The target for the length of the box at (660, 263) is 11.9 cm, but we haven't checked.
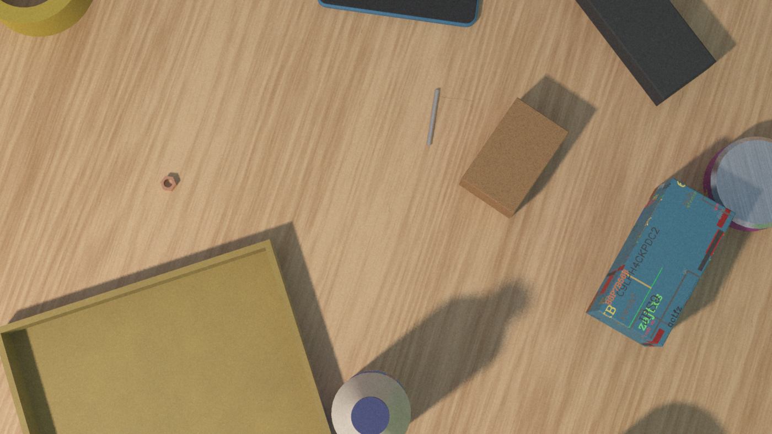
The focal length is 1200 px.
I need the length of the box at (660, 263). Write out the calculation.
Depth ≈ 106.1 cm
Opposite edges: (621, 333), (700, 193)
Apparent size = √((700 - 621)² + (333 - 193)²) = 161 px
Actual size = depth × apparent size / focal length = 106.1 × 161 / 1200 = 14.2 cm
